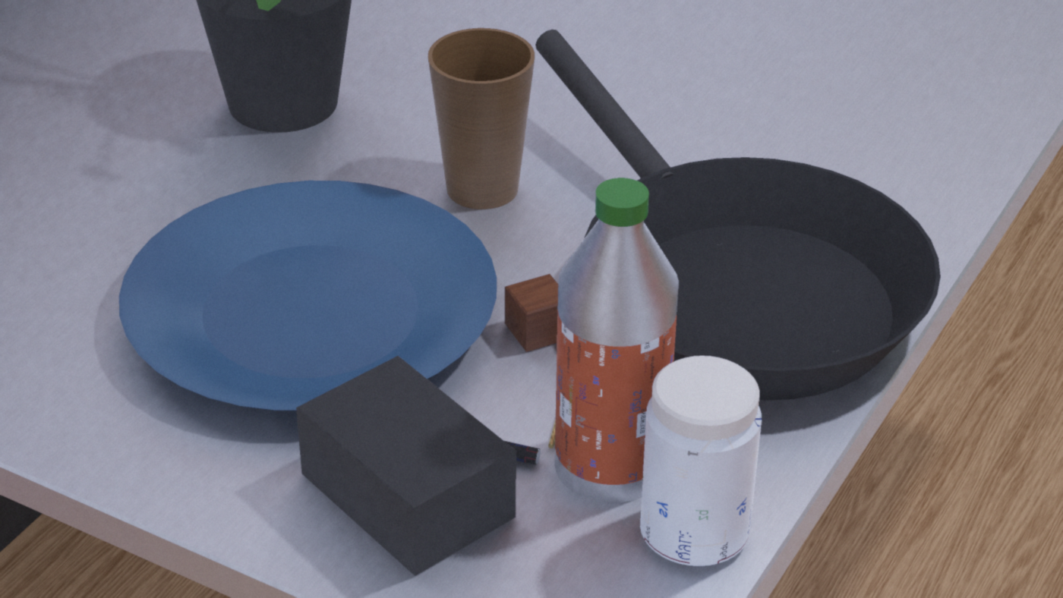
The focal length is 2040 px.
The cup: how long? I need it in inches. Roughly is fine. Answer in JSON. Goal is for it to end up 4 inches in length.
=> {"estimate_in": 5}
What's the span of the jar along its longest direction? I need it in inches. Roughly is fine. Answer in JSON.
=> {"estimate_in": 5}
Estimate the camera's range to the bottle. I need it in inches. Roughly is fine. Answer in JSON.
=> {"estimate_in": 46}
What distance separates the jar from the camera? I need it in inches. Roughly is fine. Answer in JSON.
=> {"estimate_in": 45}
